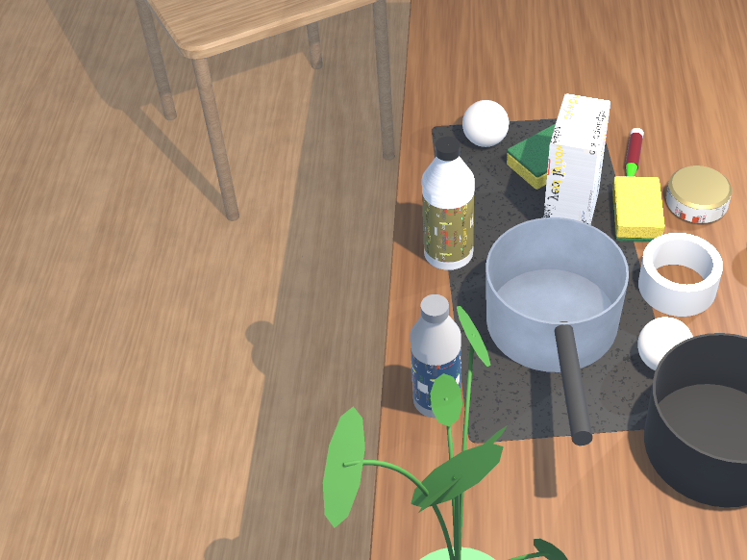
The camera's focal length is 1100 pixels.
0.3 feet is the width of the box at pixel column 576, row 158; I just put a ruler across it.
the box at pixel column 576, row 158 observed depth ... 6 feet
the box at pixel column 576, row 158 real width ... 0.3 feet
